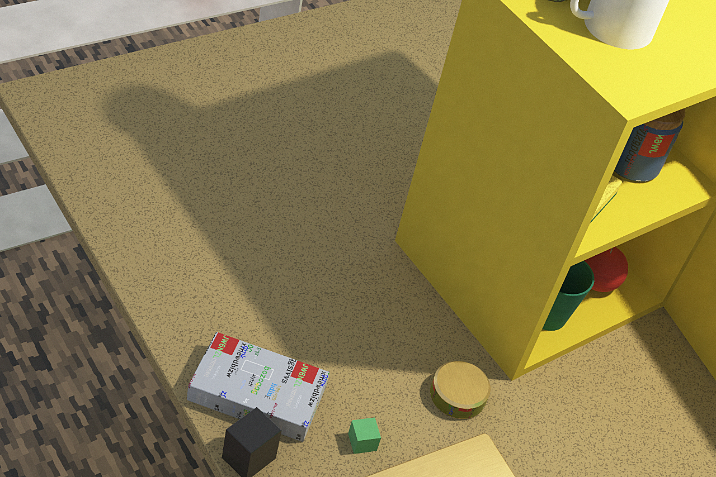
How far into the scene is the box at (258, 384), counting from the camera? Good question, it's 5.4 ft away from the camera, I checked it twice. 5.4 ft.
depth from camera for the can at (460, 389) 5.6 ft.
